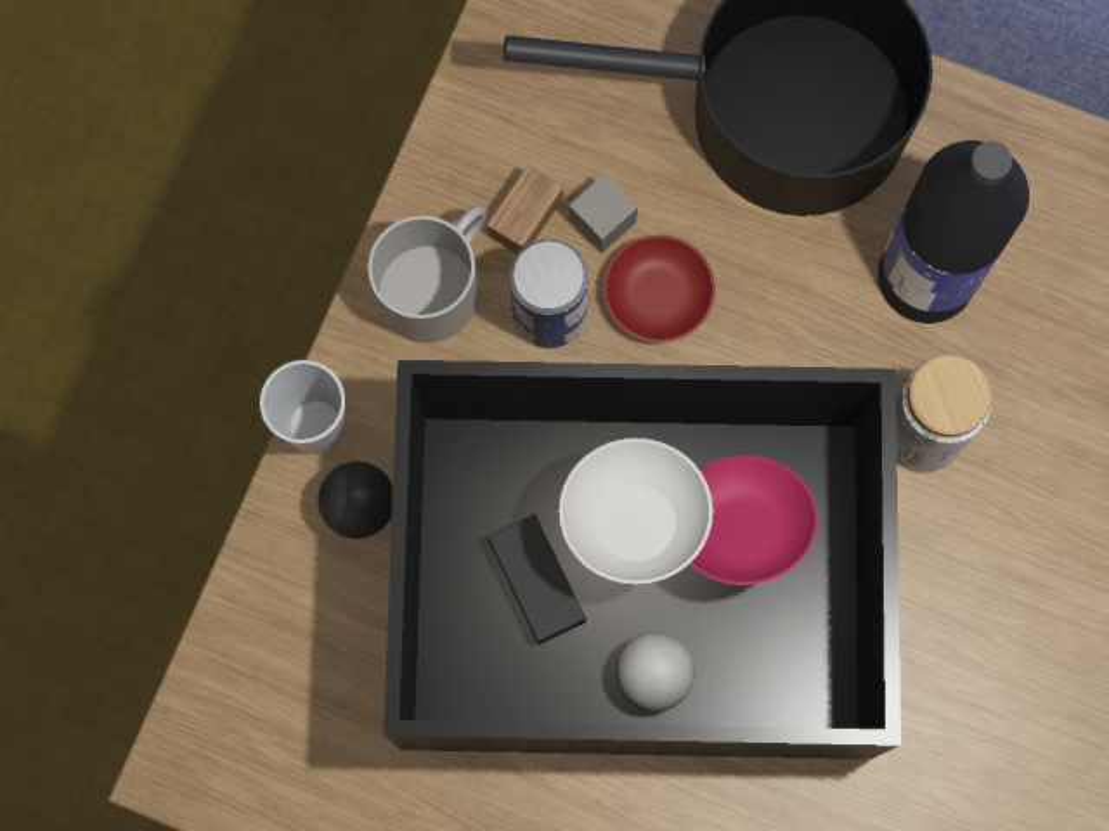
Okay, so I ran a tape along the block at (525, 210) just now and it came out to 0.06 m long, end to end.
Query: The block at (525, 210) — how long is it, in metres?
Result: 0.06 m
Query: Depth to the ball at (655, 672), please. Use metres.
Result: 1.48 m
